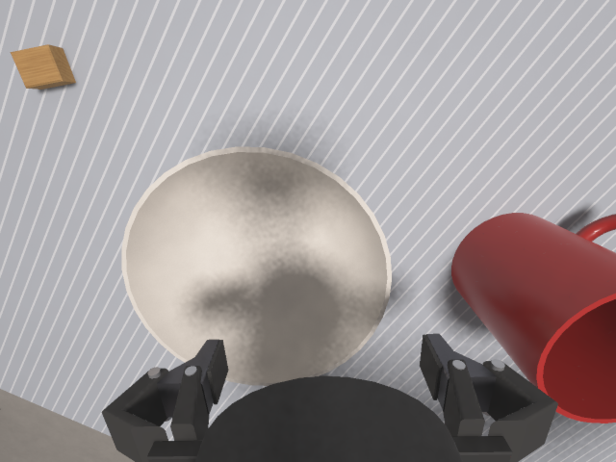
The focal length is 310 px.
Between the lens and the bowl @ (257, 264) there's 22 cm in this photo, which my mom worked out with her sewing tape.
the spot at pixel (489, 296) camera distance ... 17.3 cm
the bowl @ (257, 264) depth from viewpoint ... 22 cm
